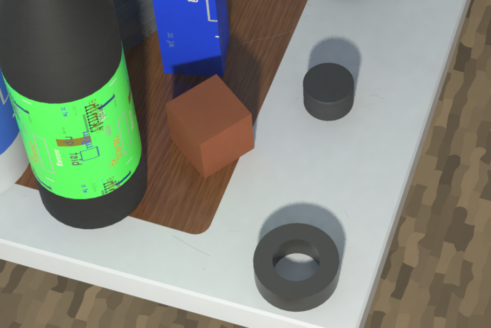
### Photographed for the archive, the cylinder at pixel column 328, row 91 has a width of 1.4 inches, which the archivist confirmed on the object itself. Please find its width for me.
1.4 inches

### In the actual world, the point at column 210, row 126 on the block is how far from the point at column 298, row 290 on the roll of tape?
5.1 inches

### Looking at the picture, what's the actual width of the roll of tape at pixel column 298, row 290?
2.2 inches

